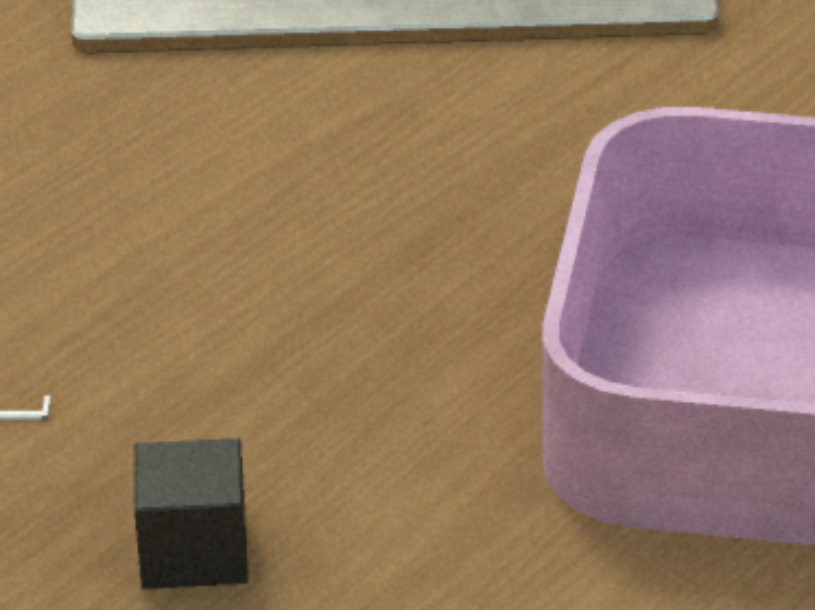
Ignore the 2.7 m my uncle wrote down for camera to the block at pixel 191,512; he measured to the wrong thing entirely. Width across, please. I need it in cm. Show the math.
Distance ≈ 166.6 cm
Edge pixels: (136, 516), (243, 510)
Size in pixels = sqrt((243 - 136)^2 + (516 - 510)^2) = 107 px
Focal length ≈ 3830 px
True size = distance * size in pixels / focal length = 166.6 * 107 / 3830 = 4.7 cm
